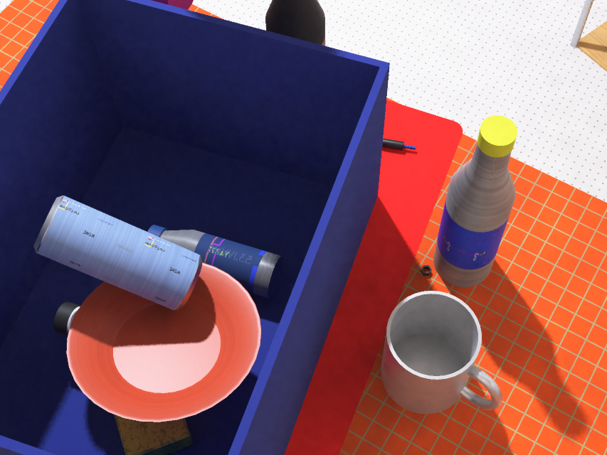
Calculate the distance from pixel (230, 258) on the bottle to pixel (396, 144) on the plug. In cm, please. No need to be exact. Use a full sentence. Between pixel (230, 258) on the bottle and pixel (396, 144) on the plug, the distance is 23 centimetres.
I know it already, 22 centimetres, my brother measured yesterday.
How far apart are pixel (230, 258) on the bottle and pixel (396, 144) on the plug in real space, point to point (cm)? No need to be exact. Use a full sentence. The direct distance between pixel (230, 258) on the bottle and pixel (396, 144) on the plug works out to 22 centimetres.
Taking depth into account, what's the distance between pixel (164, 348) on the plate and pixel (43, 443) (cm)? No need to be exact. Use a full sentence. The Euclidean distance from pixel (164, 348) on the plate to pixel (43, 443) measures 15 centimetres.
